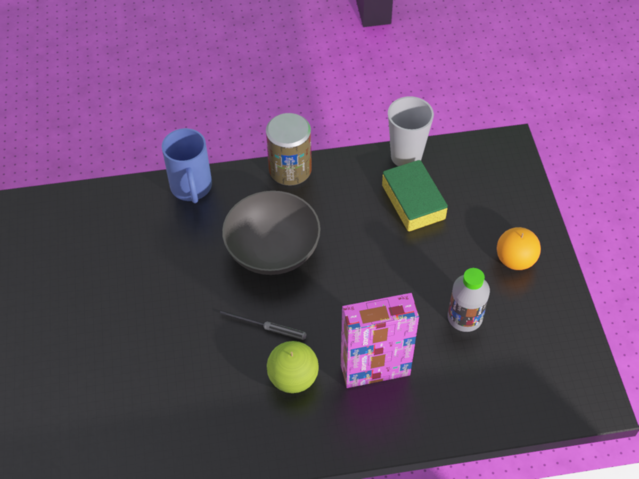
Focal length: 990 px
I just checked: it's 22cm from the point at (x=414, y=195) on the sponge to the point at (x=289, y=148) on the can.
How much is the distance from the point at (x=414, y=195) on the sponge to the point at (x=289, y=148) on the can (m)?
0.22
